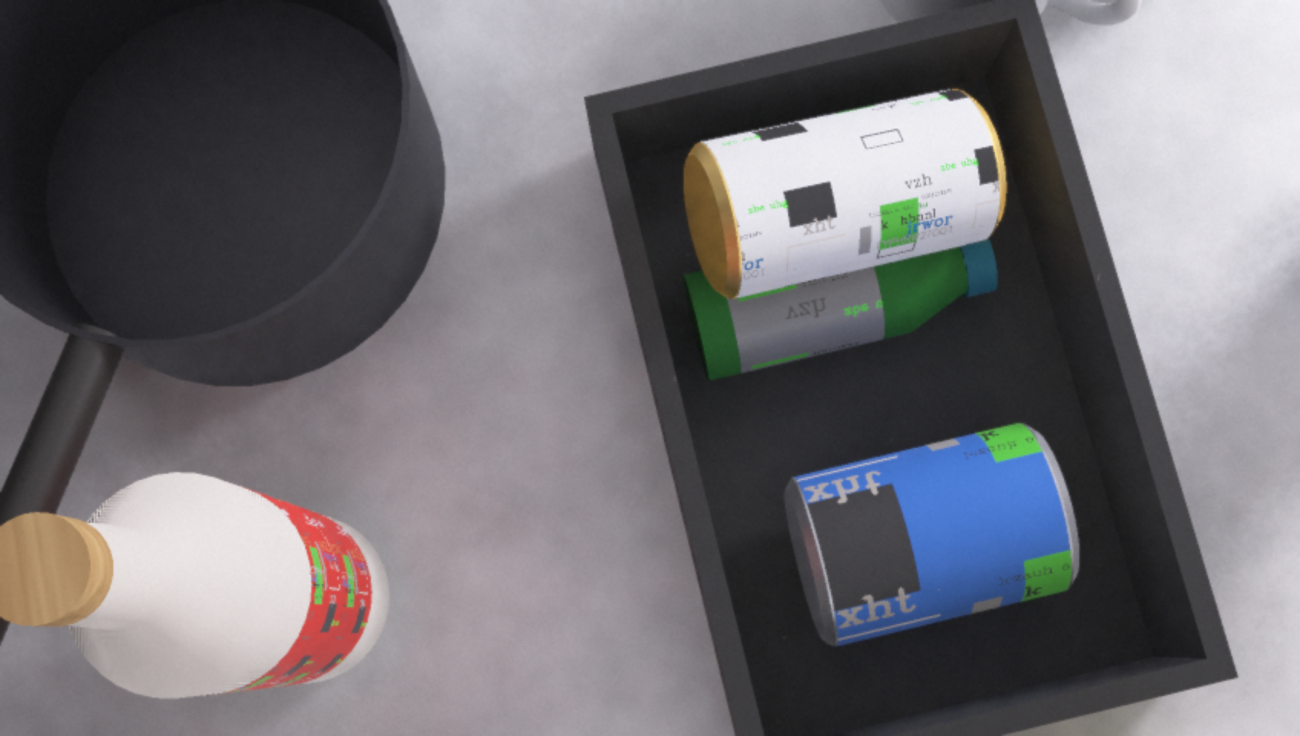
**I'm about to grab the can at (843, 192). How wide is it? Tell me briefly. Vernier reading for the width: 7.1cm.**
According to the information above, 7.1cm.

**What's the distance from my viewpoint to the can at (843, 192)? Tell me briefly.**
69.4cm.

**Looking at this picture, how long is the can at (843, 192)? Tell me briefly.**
It's 14.9cm long.

